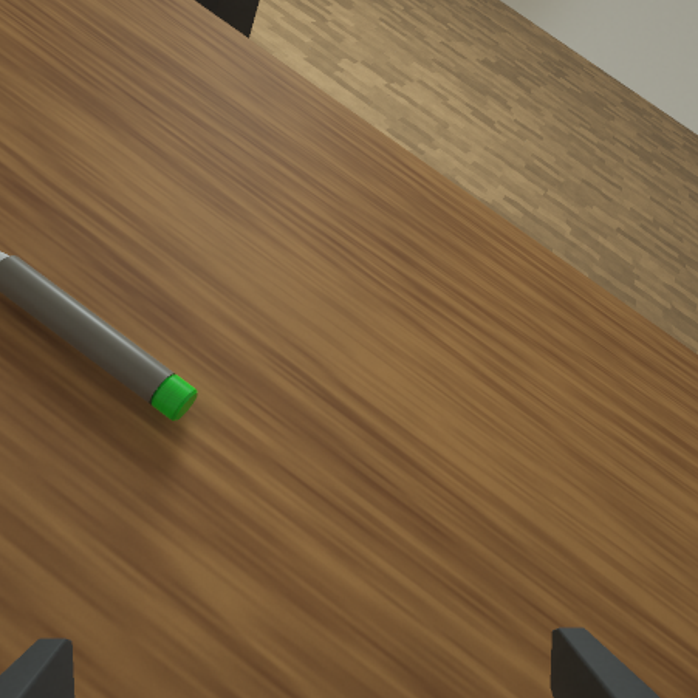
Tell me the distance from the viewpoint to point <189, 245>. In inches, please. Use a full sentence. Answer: The scene depth at point <189, 245> is 10.2 inches.
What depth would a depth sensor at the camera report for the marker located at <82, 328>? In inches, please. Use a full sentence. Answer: In camera coordinates, the marker located at <82, 328> has a depth of 7.6 inches.
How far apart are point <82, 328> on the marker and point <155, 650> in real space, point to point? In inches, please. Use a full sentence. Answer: Taking depth into account, point <82, 328> on the marker and point <155, 650> are 4.2 inches apart.
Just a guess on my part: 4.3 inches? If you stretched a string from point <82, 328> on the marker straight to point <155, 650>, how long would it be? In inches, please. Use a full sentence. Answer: The 3D distance between point <82, 328> on the marker and point <155, 650> comes to 4.2 inches.
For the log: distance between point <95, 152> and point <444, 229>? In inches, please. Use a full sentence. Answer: The 3D distance between point <95, 152> and point <444, 229> comes to 8.1 inches.
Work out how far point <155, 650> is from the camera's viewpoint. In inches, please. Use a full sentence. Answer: The camera sees point <155, 650> at a depth of 6.1 inches.
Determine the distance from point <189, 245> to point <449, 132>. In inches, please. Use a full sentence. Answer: From point <189, 245> to point <449, 132> it is 87.6 inches.
